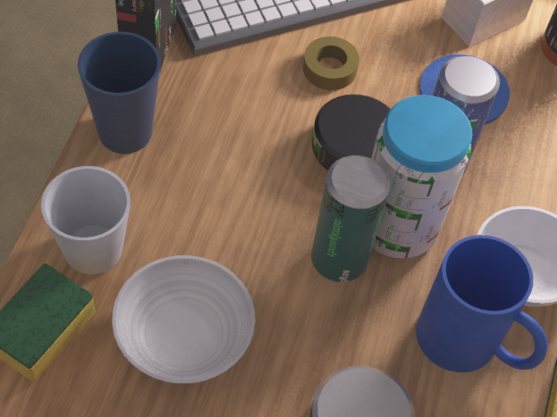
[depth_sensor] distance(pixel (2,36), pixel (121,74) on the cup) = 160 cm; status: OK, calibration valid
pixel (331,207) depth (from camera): 100.4 cm
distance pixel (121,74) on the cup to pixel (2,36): 160 cm
